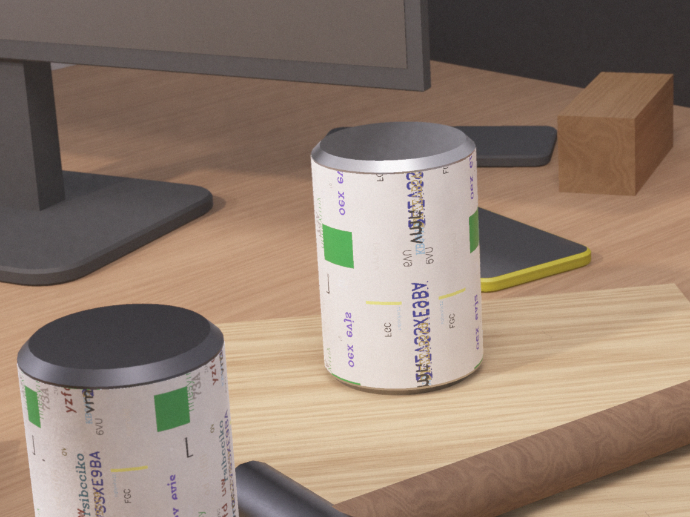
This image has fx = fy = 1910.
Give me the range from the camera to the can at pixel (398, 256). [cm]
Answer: Roughly 83.7 cm
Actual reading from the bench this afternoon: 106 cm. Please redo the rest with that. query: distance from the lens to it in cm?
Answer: 106 cm
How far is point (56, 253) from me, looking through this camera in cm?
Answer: Roughly 134.1 cm
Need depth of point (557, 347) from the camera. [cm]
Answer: Roughly 114.9 cm
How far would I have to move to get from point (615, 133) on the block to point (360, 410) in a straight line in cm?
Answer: Roughly 43.6 cm
